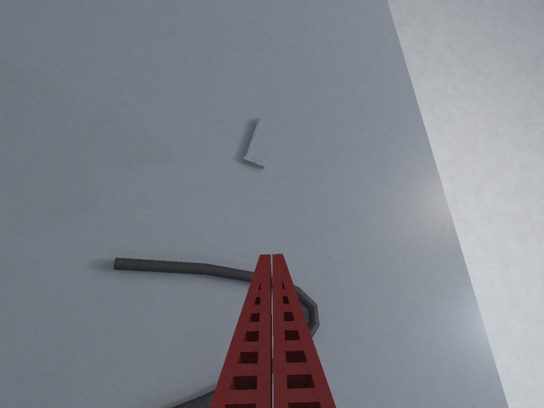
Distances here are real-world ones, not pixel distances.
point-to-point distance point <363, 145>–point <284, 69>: 96 mm
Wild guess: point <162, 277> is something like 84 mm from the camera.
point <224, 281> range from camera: 199 mm
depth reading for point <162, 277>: 191 mm
